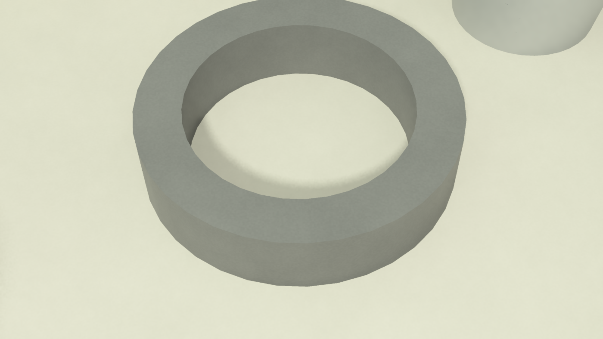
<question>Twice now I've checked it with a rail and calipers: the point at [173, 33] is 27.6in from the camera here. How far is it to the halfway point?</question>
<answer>It works out to 13.8in.</answer>
